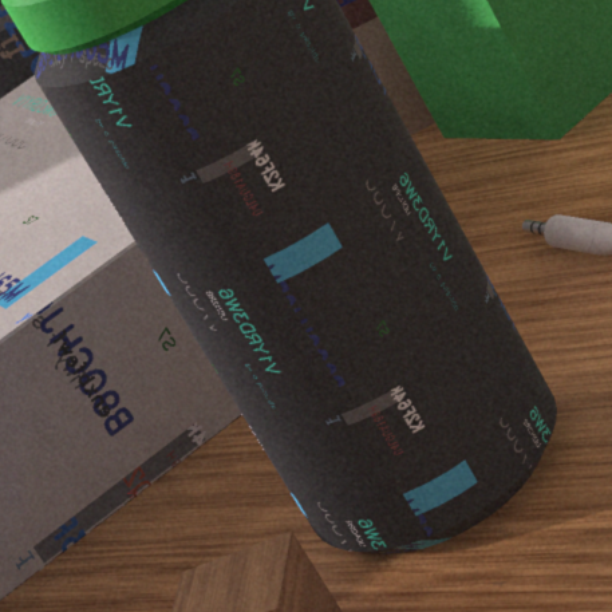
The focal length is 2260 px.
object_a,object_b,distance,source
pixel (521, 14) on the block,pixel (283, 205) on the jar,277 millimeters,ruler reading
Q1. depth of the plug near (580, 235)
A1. roughly 790 millimeters

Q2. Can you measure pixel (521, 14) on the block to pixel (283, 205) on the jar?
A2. 277 millimeters

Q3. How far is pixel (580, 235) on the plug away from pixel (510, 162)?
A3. roughly 113 millimeters

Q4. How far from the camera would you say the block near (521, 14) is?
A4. roughly 876 millimeters

